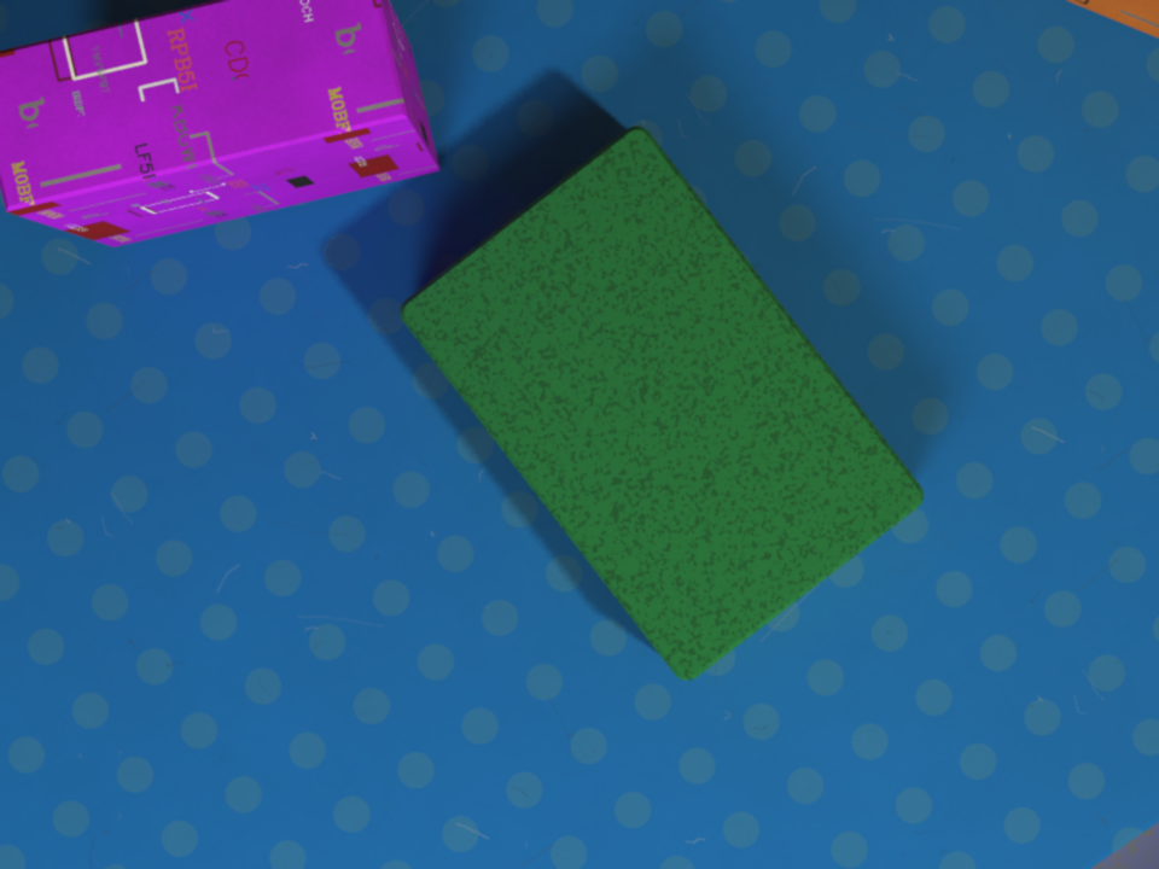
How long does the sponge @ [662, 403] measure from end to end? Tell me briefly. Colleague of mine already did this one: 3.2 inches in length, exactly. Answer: It's 3.2 inches.
